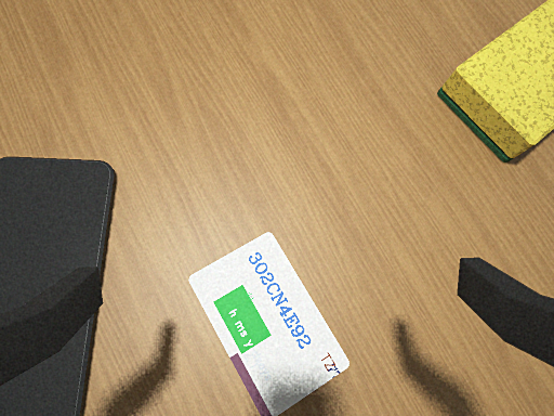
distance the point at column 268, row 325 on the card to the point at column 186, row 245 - 64 mm
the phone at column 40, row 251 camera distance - 215 mm
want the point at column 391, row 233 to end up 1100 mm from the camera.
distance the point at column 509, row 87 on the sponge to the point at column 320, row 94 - 114 mm
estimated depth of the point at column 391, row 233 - 241 mm
